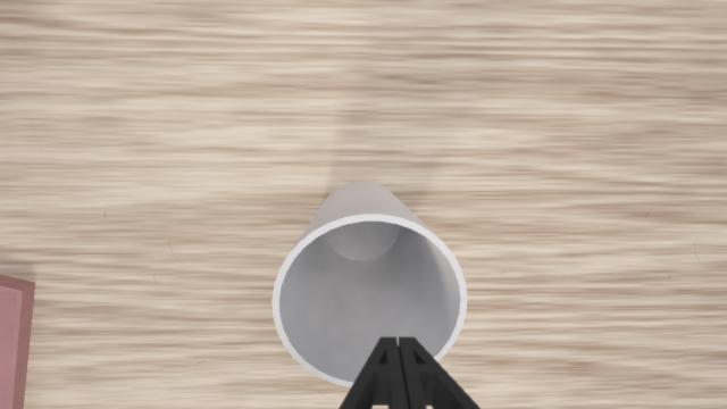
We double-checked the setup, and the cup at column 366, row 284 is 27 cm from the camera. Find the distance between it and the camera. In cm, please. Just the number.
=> 27
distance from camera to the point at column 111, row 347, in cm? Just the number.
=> 31.4
